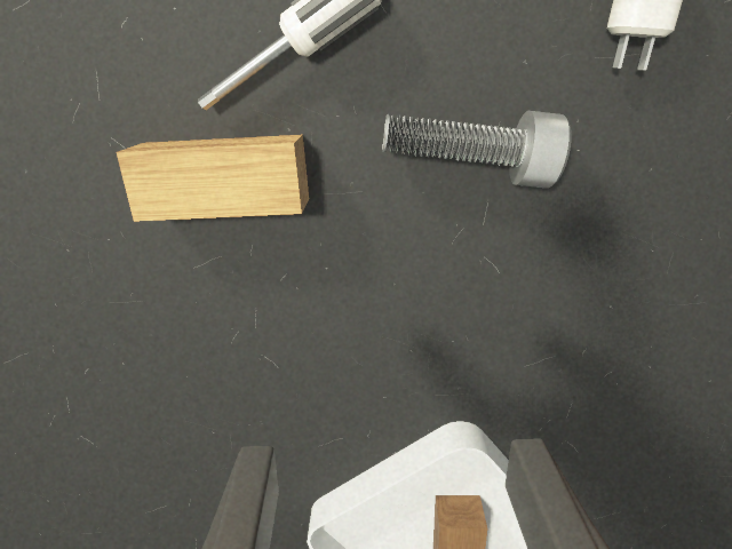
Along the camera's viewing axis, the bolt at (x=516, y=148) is 10 inches out.
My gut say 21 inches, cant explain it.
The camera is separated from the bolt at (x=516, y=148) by 10 inches.
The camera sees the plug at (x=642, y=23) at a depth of 9 inches.
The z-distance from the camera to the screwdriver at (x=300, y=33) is 9 inches.
